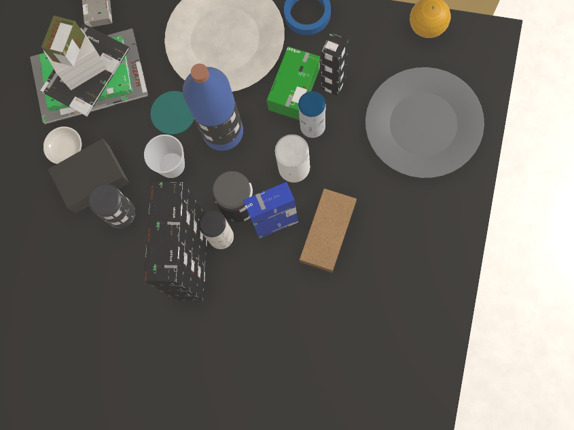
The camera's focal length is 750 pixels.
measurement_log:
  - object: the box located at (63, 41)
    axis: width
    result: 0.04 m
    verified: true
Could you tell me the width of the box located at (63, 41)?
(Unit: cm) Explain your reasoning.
Real size = 4.0 cm, as given
No estimate is needed, so the answer is 4.0 cm.
